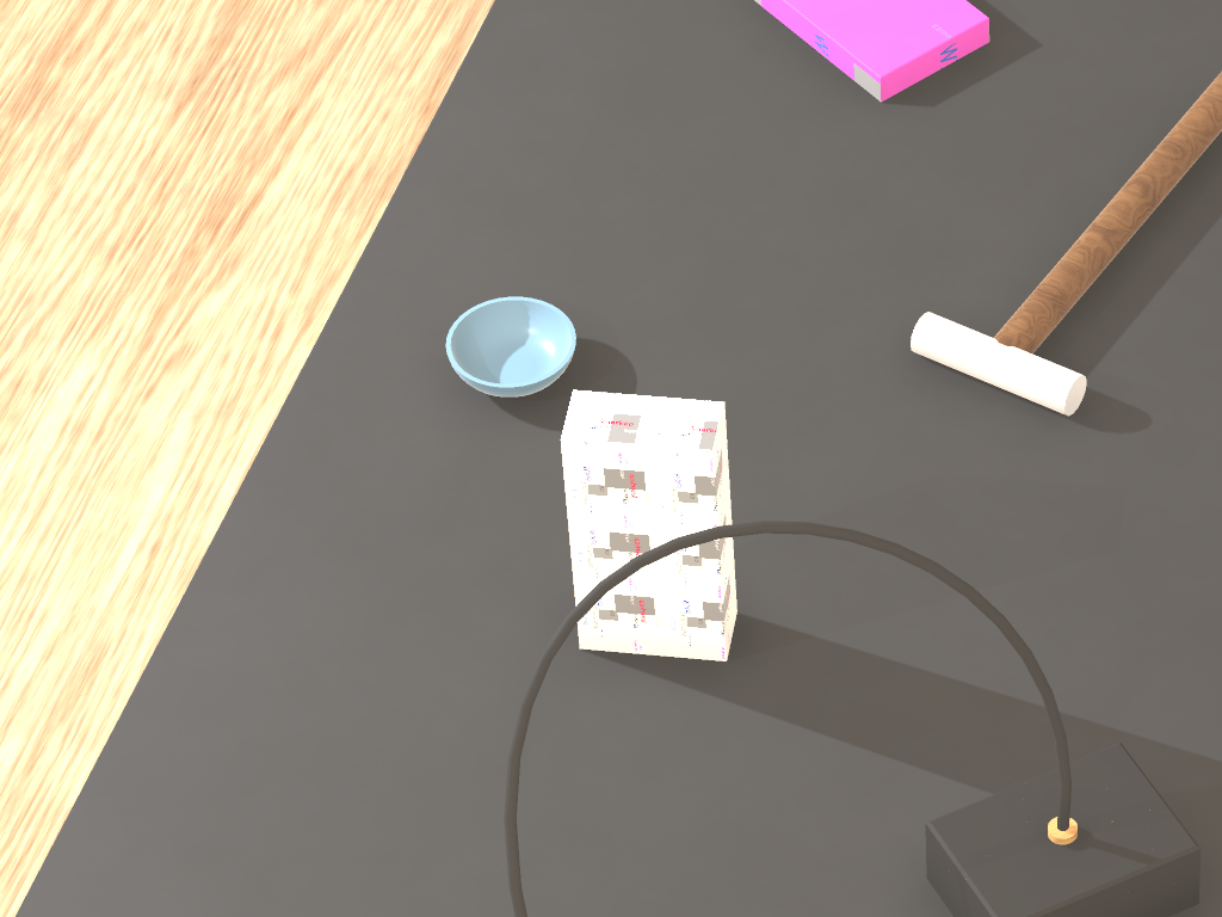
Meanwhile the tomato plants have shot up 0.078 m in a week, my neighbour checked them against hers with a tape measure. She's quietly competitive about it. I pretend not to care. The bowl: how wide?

roughly 0.08 m

